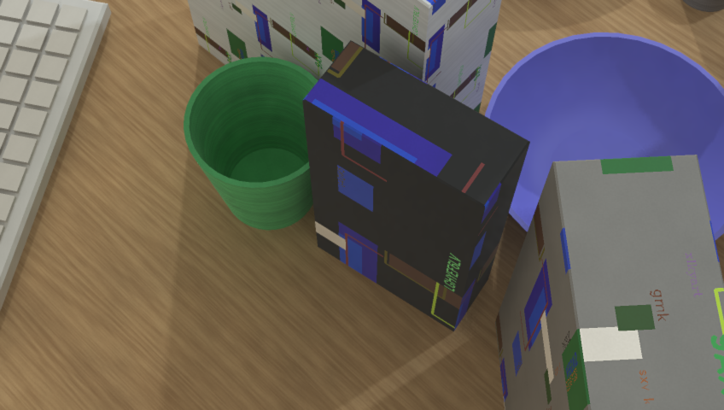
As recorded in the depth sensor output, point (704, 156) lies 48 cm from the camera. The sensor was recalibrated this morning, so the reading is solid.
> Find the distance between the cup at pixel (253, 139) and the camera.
It's 48.7 cm away.
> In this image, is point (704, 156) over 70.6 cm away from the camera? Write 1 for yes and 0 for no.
0
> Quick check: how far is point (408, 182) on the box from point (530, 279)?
Straight line: 5.6 cm.
